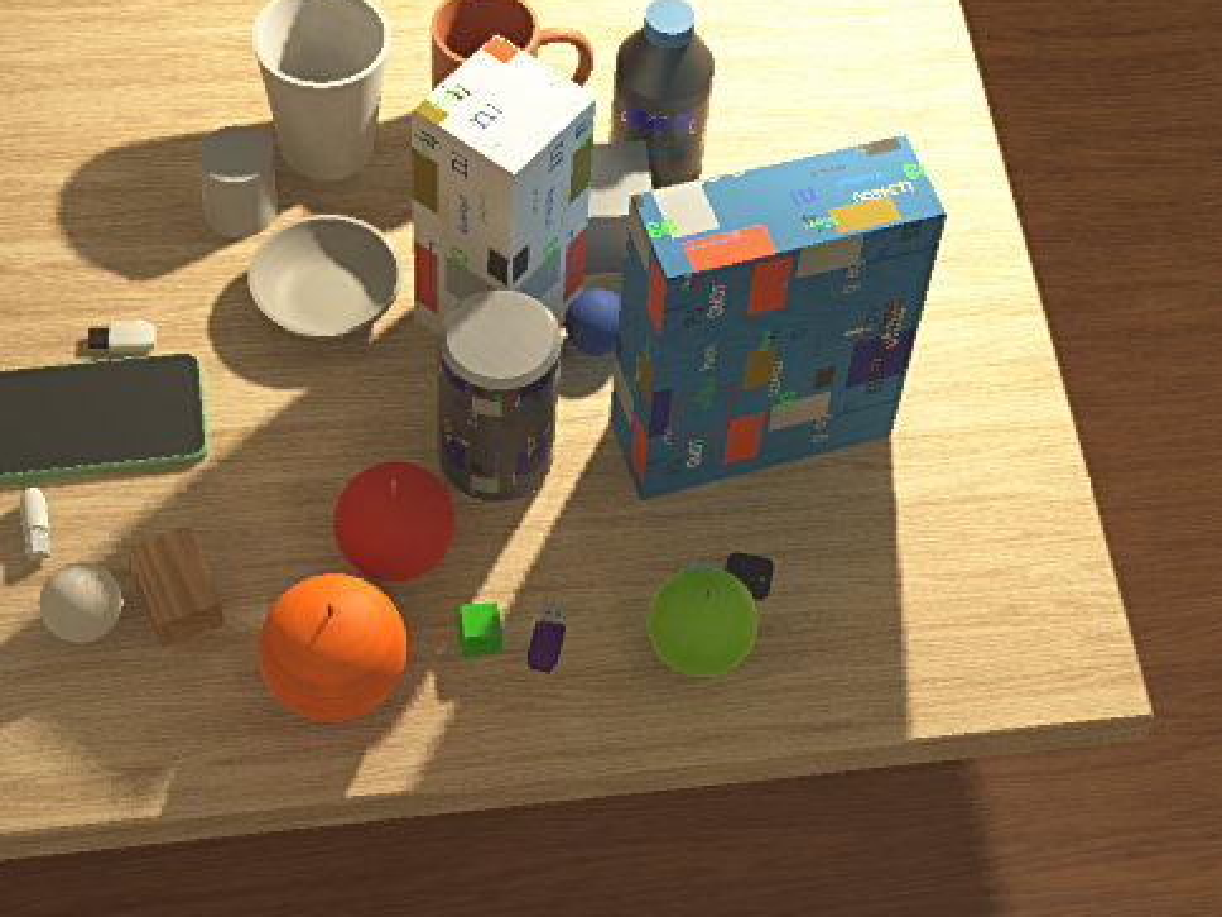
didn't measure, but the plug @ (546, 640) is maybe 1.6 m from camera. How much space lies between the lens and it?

About 1.42 m from the camera.

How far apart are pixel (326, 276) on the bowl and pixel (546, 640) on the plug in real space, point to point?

~0.28 m

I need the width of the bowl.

It measures about 0.09 m.

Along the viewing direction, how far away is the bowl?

1.55 m.

